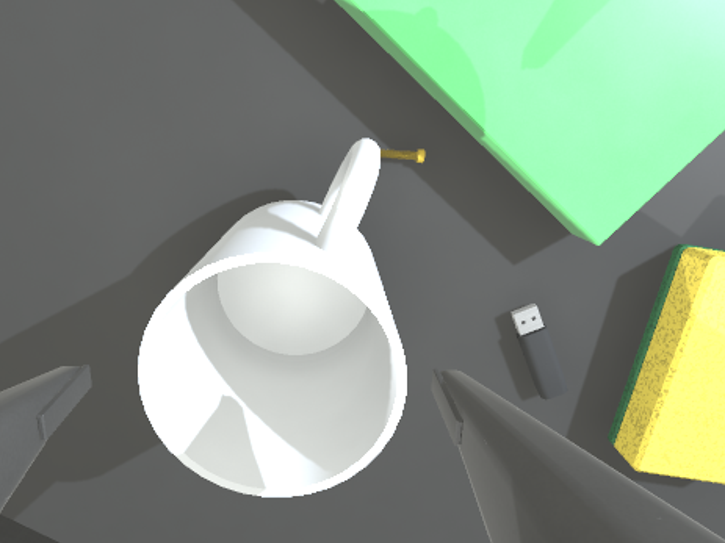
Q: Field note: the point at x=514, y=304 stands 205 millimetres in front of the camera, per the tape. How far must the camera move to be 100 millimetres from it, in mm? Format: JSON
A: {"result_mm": 105}
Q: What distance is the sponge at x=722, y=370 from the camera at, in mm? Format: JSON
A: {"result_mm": 194}
